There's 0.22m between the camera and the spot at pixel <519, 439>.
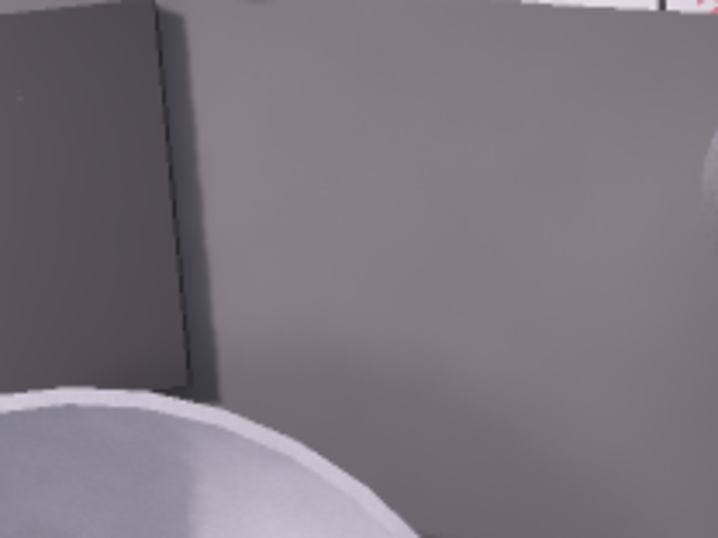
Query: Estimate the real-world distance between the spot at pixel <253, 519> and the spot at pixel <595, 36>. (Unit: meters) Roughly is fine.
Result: I get 0.11m.
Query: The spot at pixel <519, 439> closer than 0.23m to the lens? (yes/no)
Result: Yes.
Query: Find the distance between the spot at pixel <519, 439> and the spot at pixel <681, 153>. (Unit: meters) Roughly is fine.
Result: Straight line: 0.06m.
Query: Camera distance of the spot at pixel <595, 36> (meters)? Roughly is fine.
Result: The camera is 0.23m from the spot at pixel <595, 36>.
